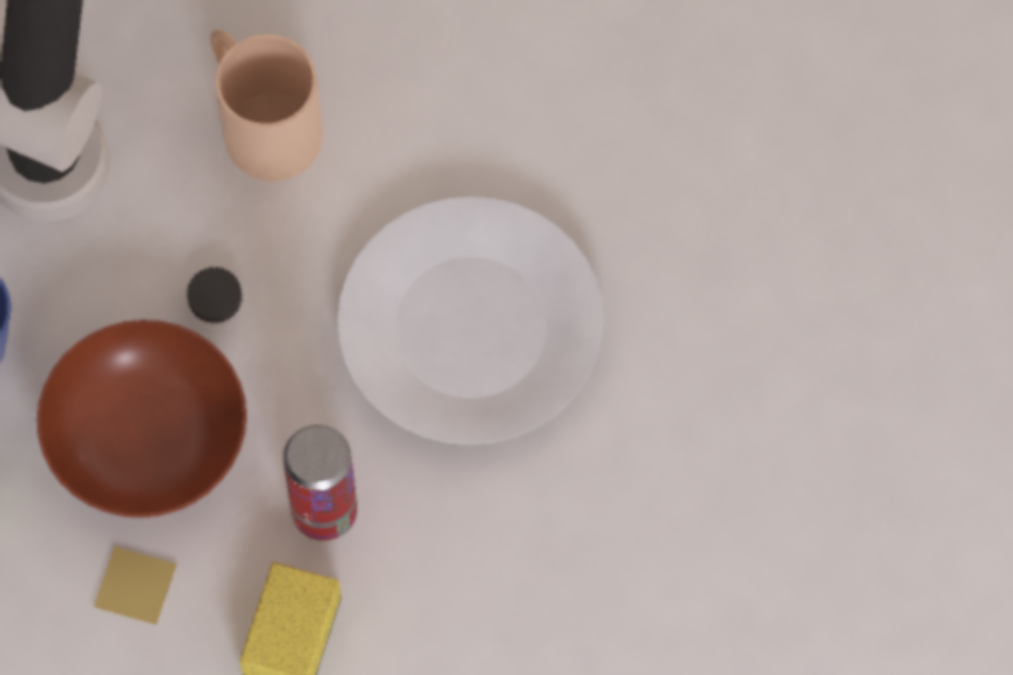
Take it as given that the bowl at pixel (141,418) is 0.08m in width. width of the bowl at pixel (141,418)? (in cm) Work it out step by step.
Physical span: about 8.0 cm (your figure)
No estimate is needed, so the answer is 8.0 cm.
